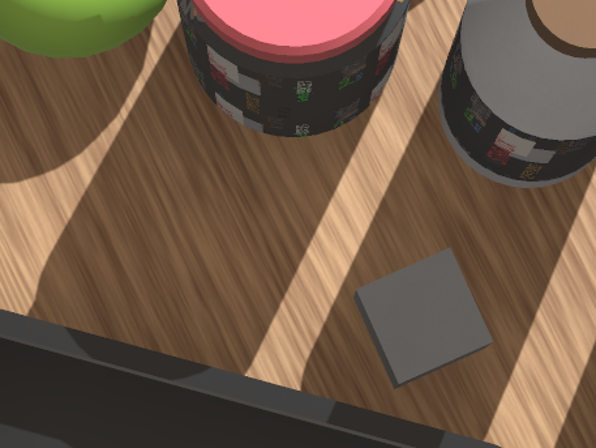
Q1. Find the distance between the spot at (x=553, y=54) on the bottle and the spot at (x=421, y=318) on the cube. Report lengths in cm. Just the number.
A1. 12.6

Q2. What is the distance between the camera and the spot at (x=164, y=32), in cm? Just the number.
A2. 73.7

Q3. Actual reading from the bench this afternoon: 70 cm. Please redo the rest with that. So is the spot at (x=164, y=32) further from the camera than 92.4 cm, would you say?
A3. No

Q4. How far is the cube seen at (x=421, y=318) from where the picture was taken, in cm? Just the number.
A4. 66.2

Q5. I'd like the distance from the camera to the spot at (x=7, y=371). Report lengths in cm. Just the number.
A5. 68.5

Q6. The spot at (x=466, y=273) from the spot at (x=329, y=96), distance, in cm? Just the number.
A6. 8.8

